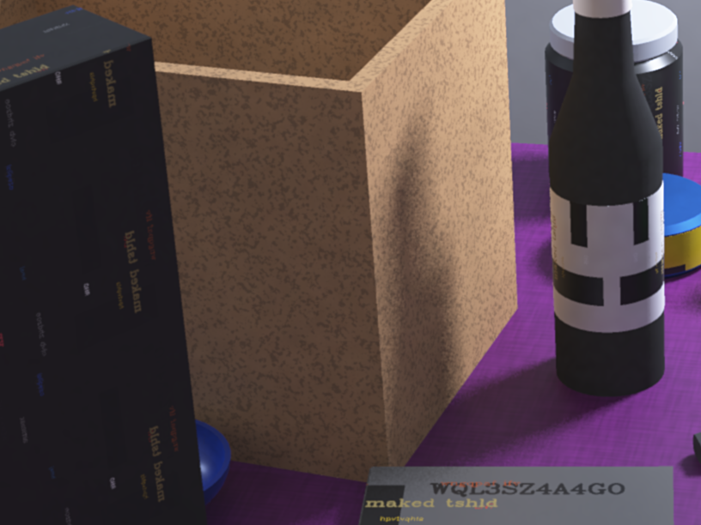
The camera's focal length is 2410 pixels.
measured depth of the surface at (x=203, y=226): 121 centimetres
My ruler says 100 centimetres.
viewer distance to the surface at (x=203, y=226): 100 centimetres
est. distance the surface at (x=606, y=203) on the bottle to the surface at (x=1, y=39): 32.6 centimetres
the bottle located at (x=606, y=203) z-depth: 103.3 centimetres
